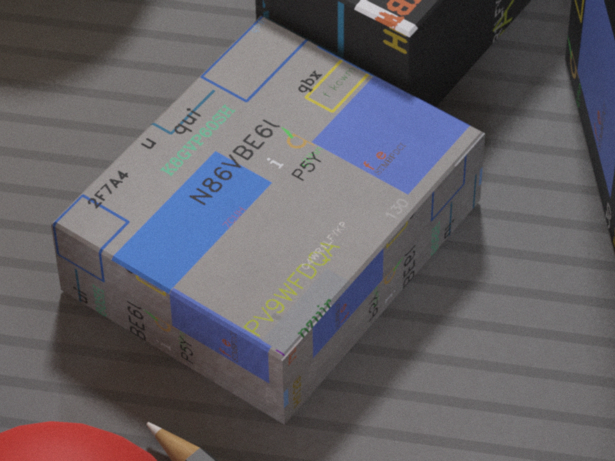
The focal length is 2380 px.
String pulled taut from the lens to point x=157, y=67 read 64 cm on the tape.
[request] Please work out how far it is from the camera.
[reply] 64 cm
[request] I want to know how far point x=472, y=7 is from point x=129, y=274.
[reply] Approximately 12 cm
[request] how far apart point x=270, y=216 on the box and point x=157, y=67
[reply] Approximately 9 cm
